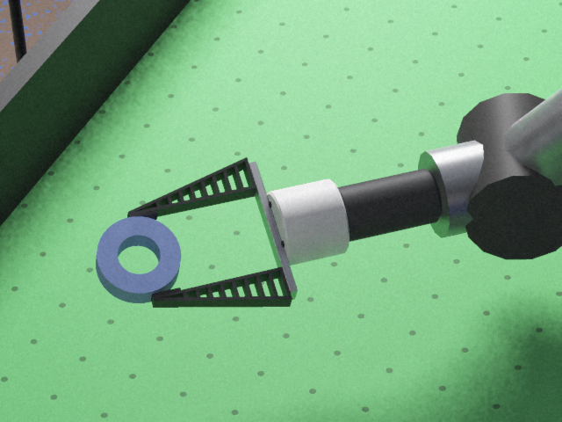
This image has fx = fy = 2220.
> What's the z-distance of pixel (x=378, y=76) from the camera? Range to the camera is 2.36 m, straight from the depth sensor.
2.36 m, as you mentioned.
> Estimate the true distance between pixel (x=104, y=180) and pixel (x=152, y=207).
It comes to 0.27 m.
